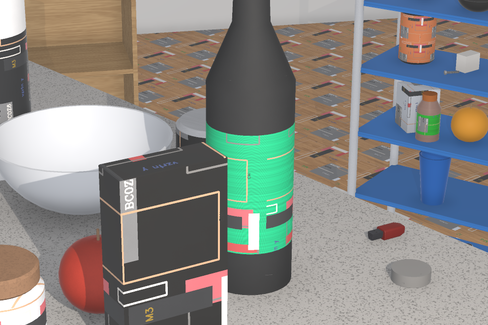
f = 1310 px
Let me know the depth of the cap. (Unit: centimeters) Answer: ~115.4 cm.
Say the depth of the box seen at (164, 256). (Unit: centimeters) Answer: ~100.5 cm.
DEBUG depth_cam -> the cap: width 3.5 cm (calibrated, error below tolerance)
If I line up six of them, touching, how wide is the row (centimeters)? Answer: 21 cm.
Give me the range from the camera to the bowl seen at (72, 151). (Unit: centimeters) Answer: ~141.8 cm.
